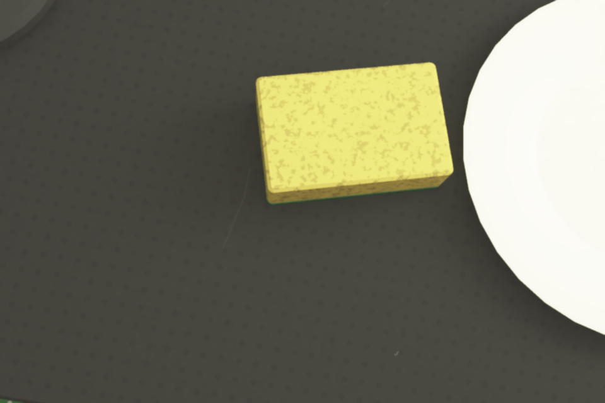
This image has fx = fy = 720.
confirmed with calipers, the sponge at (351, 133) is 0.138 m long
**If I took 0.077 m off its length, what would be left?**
0.061 m.

